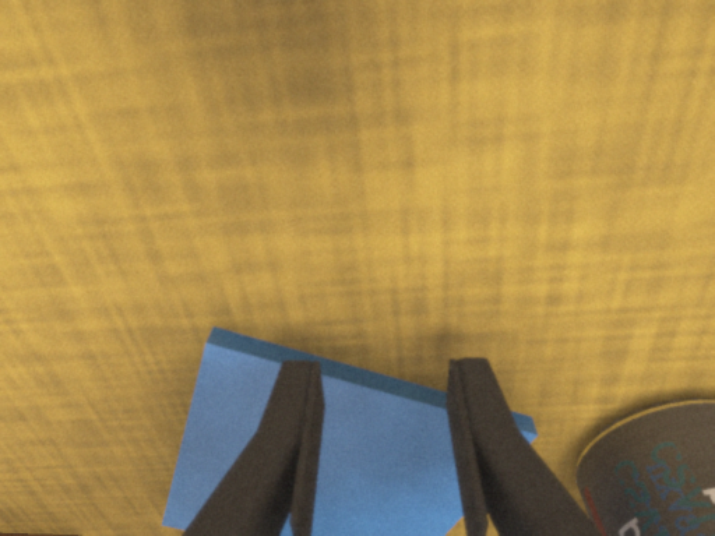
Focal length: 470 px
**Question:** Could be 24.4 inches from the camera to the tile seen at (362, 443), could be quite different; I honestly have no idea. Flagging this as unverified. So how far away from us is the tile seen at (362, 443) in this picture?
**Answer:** That's 5.1 inches.

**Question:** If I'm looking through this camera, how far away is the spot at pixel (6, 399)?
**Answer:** I'd say 5.2 inches.

